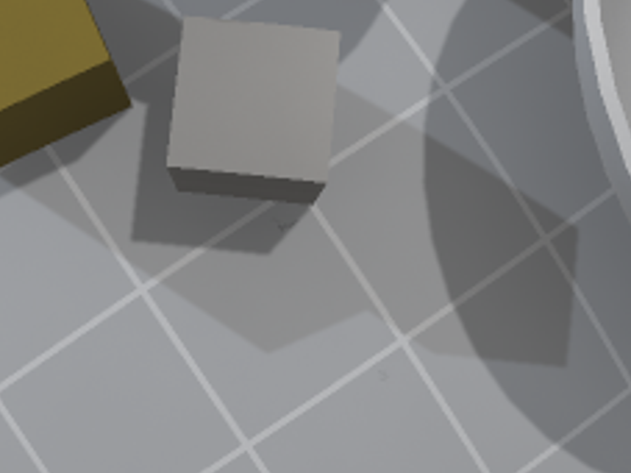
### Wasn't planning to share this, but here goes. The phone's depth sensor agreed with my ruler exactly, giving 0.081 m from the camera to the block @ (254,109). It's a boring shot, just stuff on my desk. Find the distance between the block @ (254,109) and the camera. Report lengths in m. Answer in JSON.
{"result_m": 0.081}

